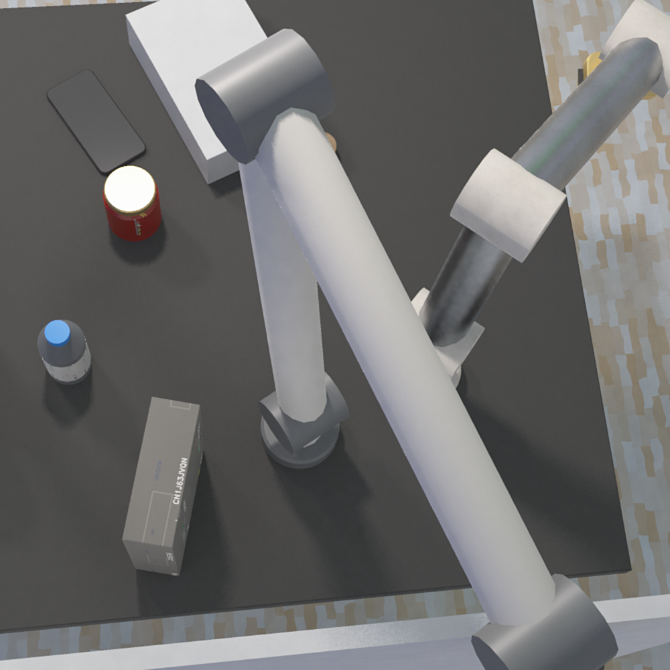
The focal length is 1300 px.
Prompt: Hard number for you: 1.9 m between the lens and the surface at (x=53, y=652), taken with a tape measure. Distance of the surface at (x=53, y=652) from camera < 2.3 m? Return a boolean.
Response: True

